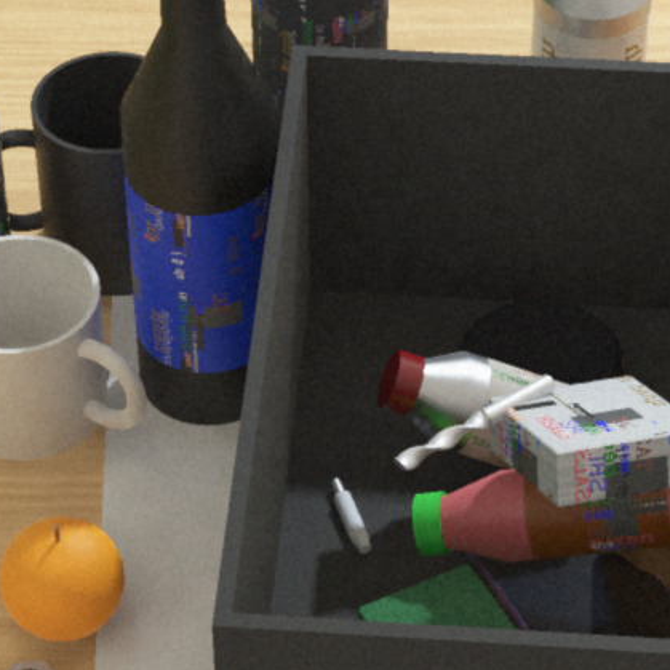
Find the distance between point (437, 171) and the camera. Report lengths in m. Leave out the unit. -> 1.55
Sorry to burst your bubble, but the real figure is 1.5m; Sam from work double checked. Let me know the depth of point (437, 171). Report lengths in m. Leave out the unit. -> 1.5
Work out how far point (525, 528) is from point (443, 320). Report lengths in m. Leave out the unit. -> 0.22
